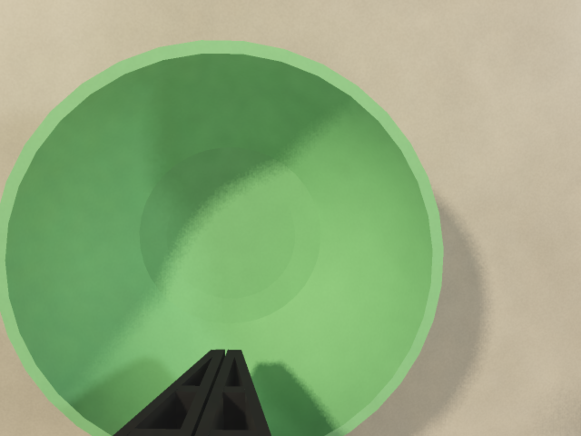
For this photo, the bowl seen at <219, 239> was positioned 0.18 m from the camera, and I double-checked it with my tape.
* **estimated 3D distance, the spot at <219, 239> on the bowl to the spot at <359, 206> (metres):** 0.052
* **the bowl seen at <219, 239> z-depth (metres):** 0.18
